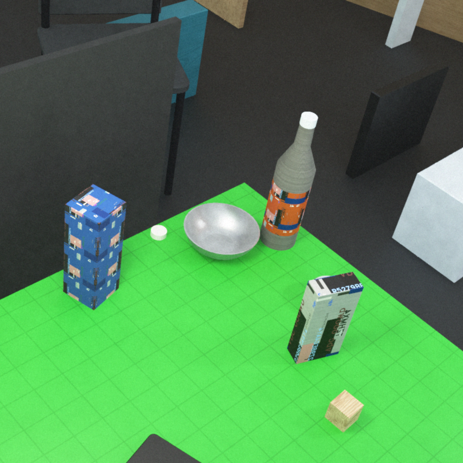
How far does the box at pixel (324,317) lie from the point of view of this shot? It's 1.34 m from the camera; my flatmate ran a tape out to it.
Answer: 1.34 m
